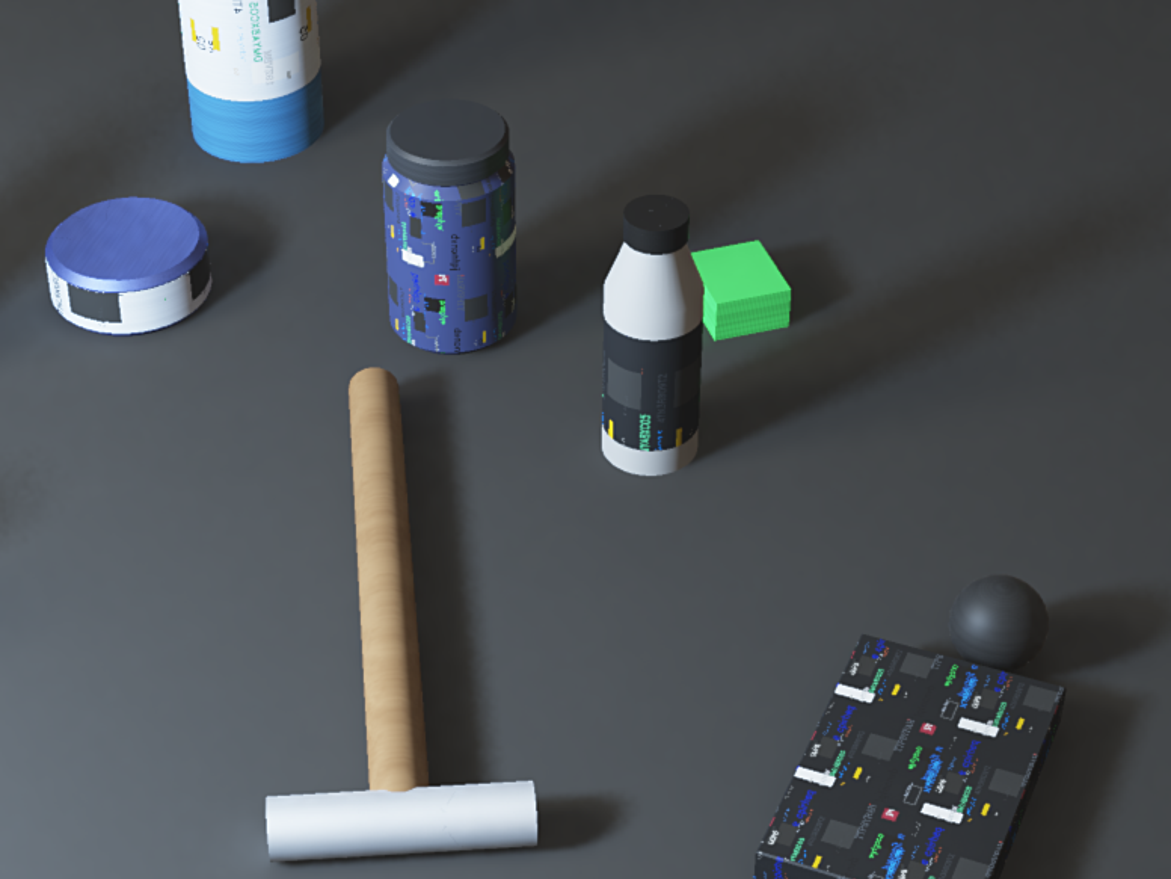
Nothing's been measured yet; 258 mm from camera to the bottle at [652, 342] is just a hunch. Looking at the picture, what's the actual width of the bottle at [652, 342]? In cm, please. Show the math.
Distance from the camera ≈ 124.3 cm
Opposite edges: (604, 334), (703, 336)
Apparent size = √((703 − 604)² + (336 − 334)²) = 99 px
Focal length ≈ 2670 px
Physical size = distance from the camera × apparent size / focal length = 124.3 × 99 / 2670 = 4.6 cm
